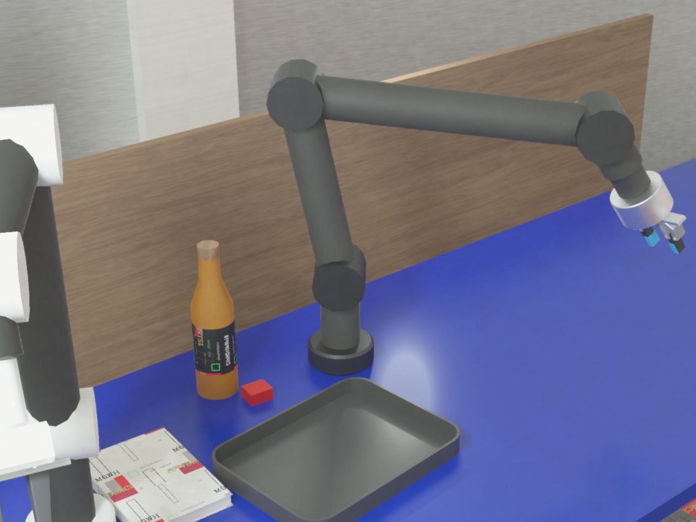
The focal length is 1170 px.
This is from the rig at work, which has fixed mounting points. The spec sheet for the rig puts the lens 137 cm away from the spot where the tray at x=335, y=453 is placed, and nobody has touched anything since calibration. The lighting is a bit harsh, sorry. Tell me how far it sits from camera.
137 cm

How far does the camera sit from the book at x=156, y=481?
About 131 cm

